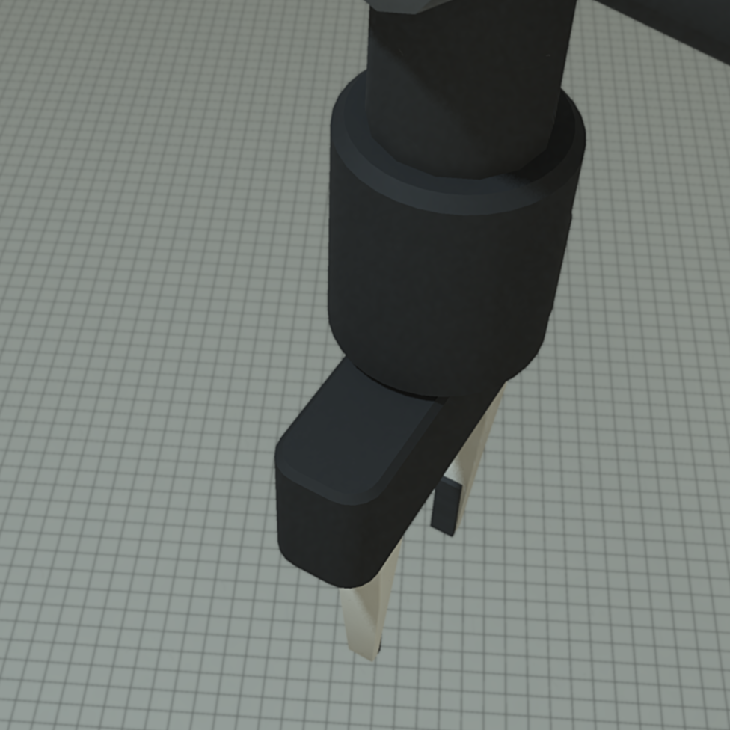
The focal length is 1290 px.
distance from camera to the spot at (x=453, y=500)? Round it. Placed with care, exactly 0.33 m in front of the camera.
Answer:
0.33 m.
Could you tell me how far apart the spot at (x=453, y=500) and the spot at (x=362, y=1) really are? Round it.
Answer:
1.55 m.
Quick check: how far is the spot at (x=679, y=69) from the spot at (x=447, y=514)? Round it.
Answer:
1.47 m.
